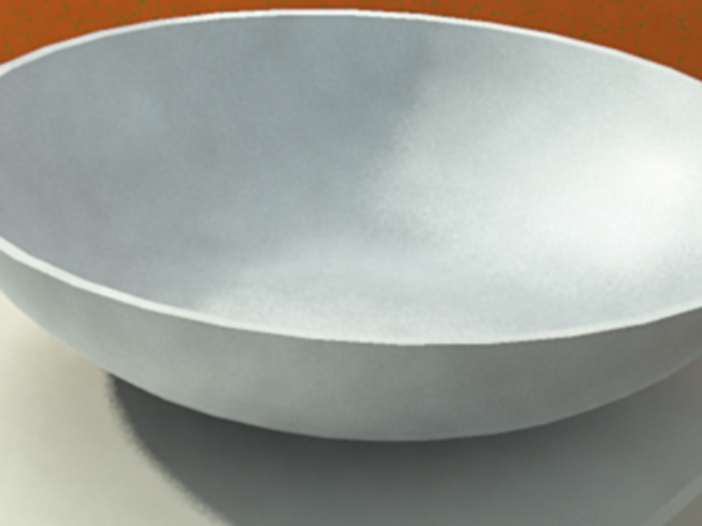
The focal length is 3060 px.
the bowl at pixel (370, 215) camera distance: 69.5 centimeters
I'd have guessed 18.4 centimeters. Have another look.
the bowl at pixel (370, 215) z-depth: 69.5 centimeters
